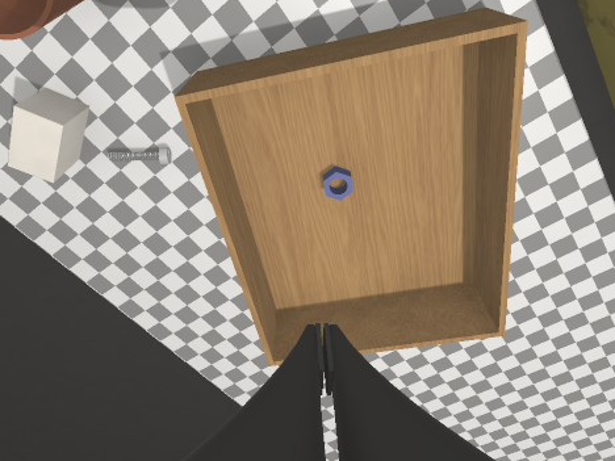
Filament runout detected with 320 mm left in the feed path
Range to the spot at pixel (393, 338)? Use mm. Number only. 439
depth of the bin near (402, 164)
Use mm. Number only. 409
